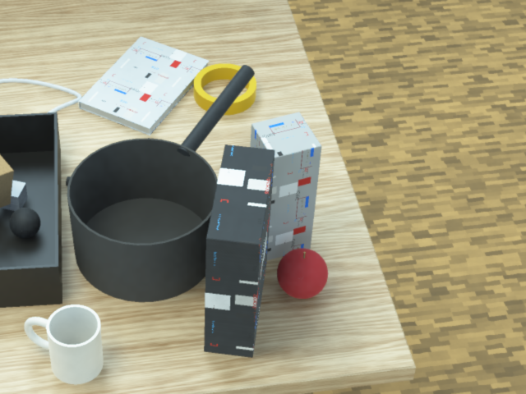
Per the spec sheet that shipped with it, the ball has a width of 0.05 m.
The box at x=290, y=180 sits 1.84 m from the camera.
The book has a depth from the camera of 2.23 m.
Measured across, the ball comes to 0.05 m.
